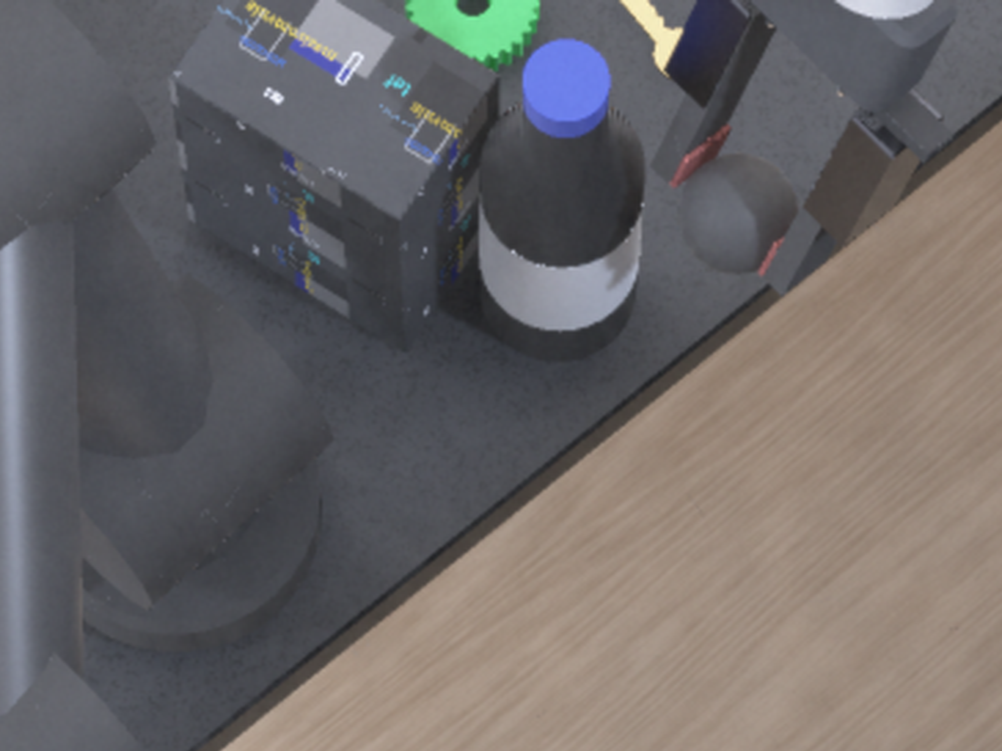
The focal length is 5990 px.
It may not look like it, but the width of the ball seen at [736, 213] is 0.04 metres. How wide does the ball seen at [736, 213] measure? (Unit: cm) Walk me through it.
Real size = 4.0 cm (as stated)
So the width is 4.0 cm.
